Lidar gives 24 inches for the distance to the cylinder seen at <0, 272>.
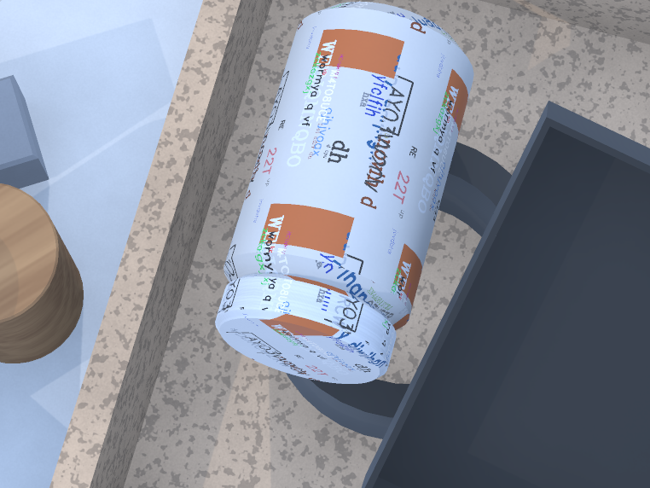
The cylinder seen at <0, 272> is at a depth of 24 inches.
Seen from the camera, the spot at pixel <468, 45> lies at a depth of 27.2 inches.
